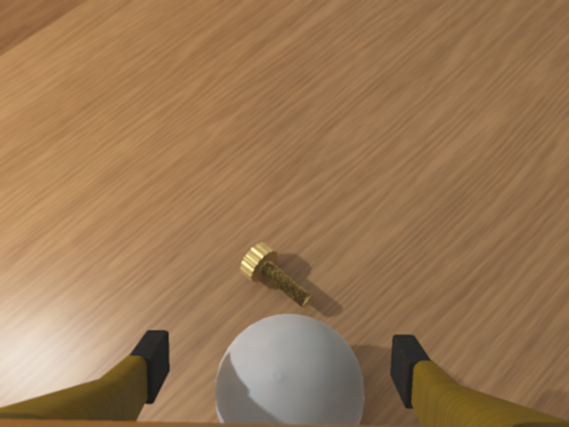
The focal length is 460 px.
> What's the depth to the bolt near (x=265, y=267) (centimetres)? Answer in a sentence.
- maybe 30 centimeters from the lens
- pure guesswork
The distance from the camera to the bolt near (x=265, y=267) is 22 cm.
